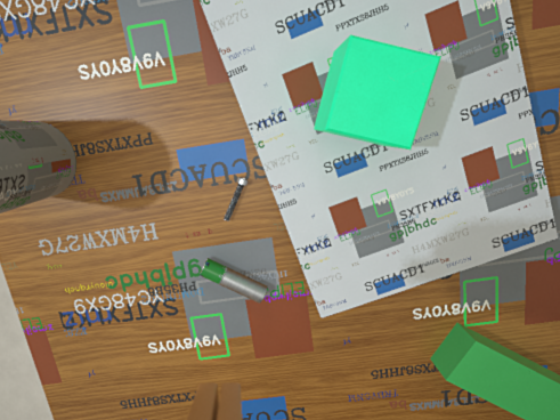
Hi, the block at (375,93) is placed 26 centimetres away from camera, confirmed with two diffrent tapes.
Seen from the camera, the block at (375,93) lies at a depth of 26 centimetres.
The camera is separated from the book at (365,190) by 33.6 centimetres.
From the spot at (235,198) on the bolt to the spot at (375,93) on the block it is 16.6 centimetres.
